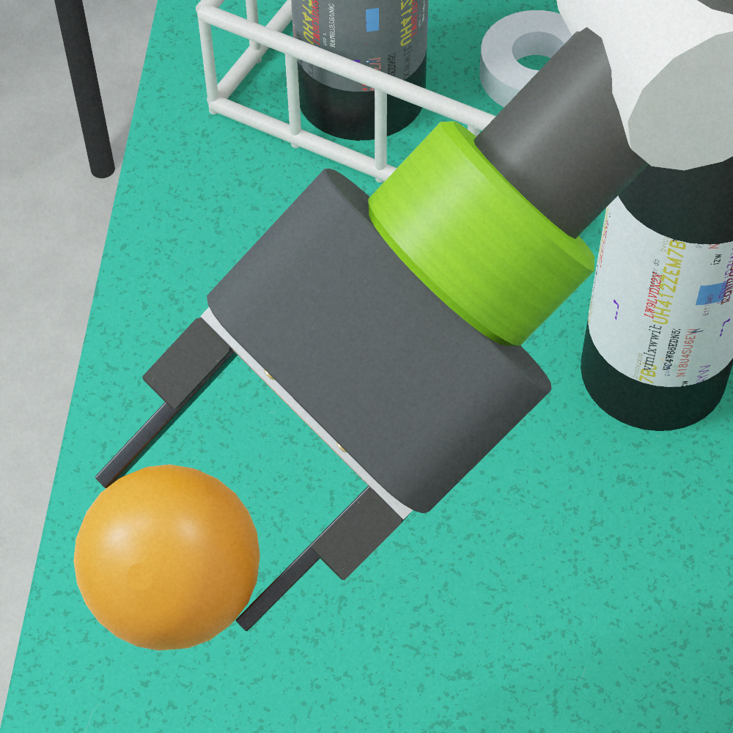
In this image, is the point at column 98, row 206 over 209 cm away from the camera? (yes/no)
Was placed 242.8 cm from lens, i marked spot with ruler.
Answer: yes
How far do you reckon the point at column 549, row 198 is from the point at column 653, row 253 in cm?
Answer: 29.3 cm
